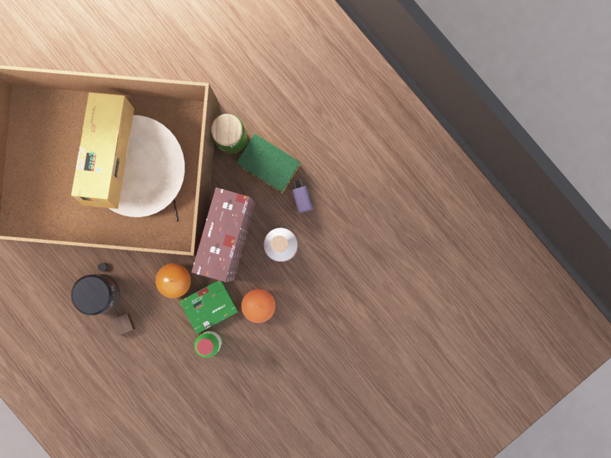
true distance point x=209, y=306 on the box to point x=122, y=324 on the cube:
0.16 m.
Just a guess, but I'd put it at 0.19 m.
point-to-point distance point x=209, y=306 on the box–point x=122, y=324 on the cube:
0.16 m.
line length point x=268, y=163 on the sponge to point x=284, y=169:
0.03 m.
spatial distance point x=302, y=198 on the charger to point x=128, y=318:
0.4 m.
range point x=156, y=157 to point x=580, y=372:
0.9 m.
